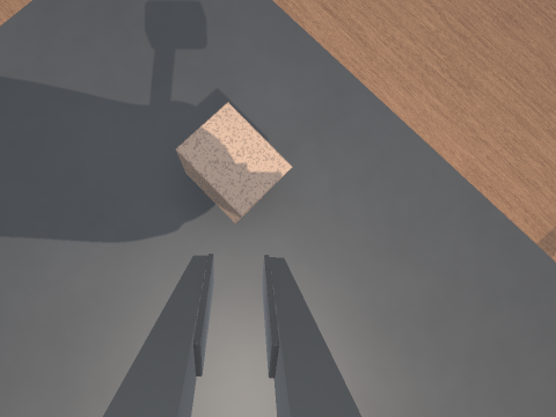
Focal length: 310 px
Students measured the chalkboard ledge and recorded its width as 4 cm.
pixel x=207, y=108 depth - 28 cm
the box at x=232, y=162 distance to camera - 21 cm
